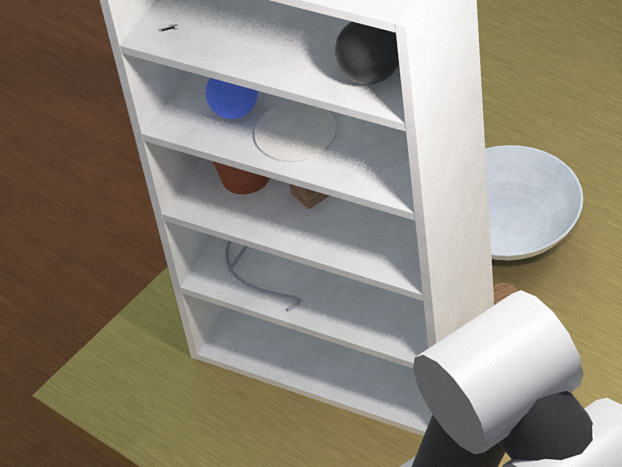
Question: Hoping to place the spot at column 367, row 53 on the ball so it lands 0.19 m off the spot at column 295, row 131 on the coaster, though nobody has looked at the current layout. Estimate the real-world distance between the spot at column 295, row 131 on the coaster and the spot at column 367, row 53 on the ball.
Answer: It comes to 0.22 m.

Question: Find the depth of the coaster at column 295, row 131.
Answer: Close to 2.03 m.

